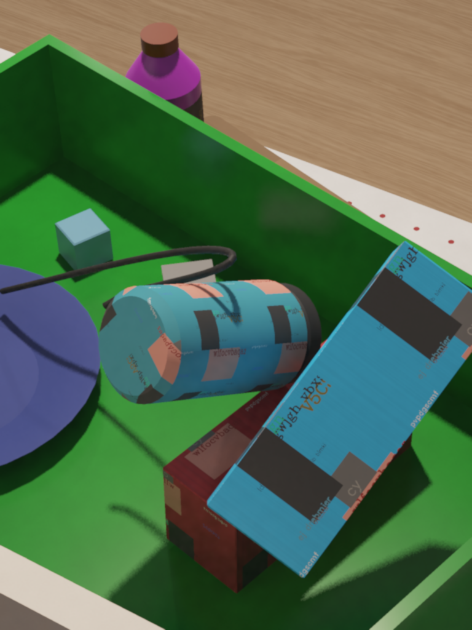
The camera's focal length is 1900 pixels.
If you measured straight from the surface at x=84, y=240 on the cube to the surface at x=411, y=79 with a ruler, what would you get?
60.4 inches

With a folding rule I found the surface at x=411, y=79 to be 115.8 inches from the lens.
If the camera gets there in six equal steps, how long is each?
19.3 inches

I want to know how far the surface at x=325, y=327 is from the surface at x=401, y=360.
11.7 inches

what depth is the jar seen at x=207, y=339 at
46.9 inches

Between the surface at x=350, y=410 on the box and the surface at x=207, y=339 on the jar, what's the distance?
4.1 inches

